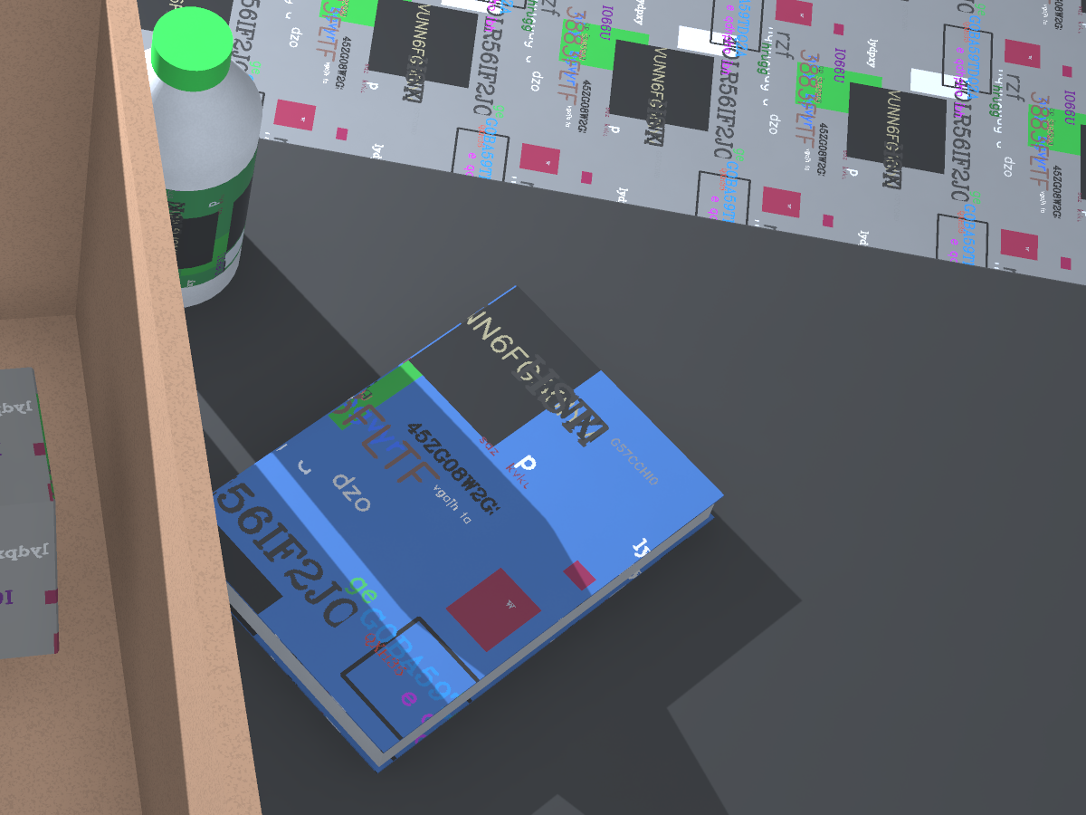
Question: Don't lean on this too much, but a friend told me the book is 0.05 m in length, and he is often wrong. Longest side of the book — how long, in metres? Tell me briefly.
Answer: I'd put the book at 0.18 m.

